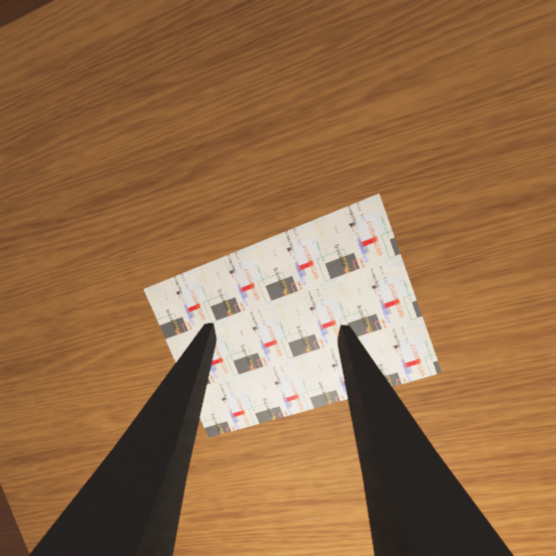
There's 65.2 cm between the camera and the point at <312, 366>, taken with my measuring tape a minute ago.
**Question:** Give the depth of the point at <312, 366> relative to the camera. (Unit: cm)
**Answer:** 65.2 cm

